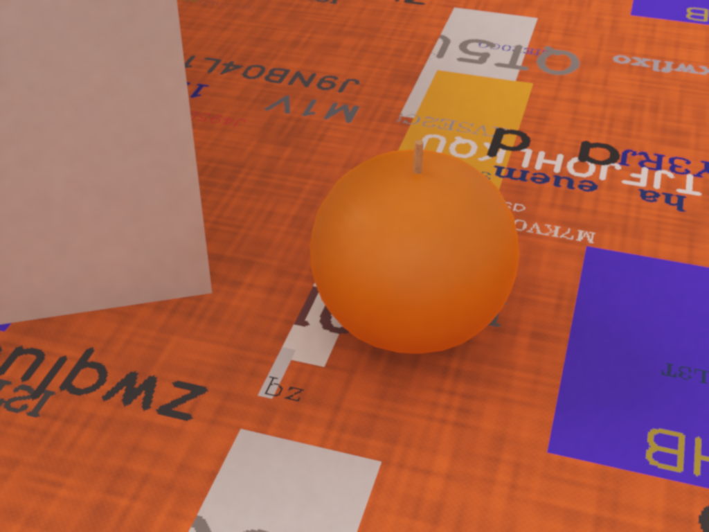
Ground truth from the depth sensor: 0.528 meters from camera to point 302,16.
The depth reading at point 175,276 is 0.347 meters.
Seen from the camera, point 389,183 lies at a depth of 0.301 meters.
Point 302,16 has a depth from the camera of 0.528 meters.
